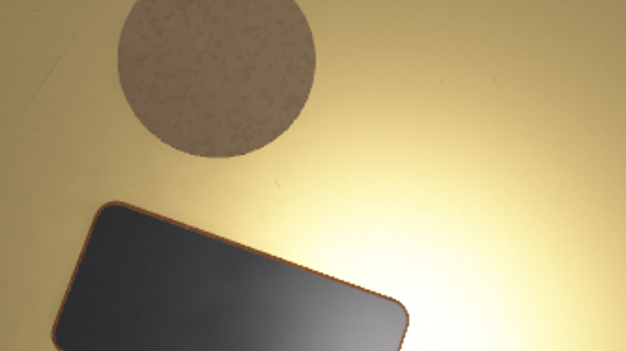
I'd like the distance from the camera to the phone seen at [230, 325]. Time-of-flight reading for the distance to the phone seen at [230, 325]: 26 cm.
26 cm
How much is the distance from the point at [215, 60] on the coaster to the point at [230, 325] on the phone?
11 cm
